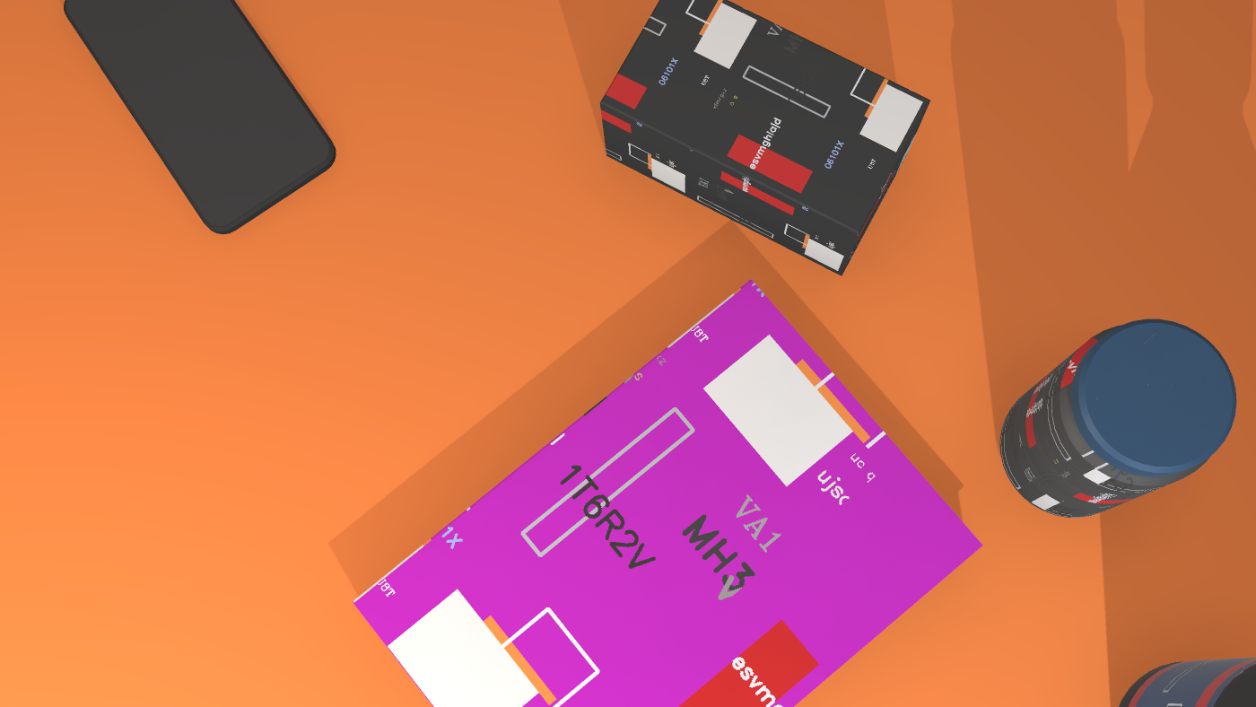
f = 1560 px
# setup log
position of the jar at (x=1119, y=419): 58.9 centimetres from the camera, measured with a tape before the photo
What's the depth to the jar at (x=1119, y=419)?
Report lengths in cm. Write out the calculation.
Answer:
Distance = 58.9 cm (given)
So the depth is 58.9 cm.
